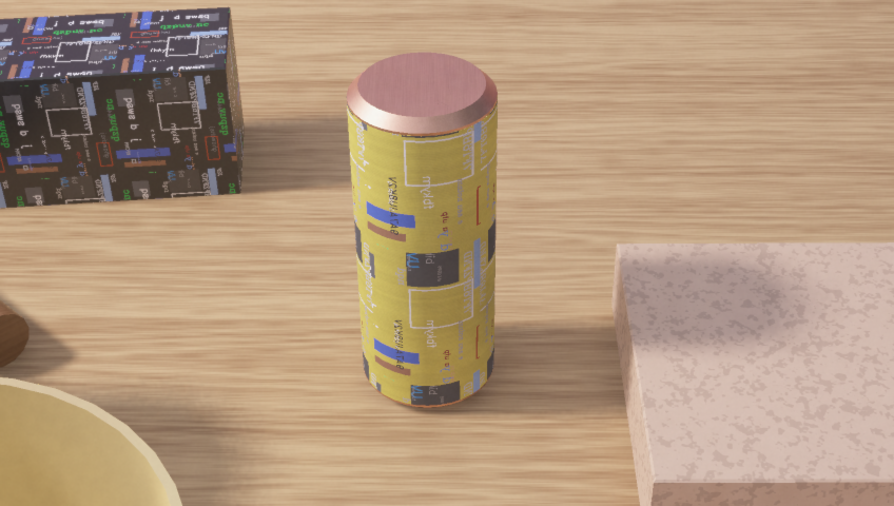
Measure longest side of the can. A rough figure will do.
approximately 5 in
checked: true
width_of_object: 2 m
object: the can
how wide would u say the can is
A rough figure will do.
Roughly 2 in. The 2 m figure must have the wrong number or unit.
